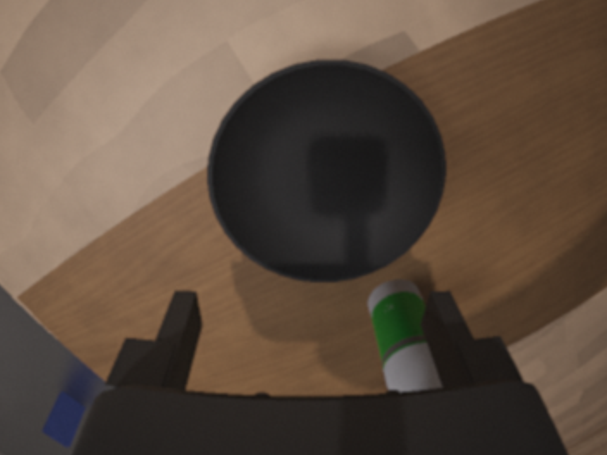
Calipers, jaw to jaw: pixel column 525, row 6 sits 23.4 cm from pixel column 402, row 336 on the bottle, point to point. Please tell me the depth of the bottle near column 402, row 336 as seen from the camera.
approximately 22.5 cm
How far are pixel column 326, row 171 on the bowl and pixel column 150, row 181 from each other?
approximately 11.8 cm
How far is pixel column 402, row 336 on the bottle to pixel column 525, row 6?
23.4 cm
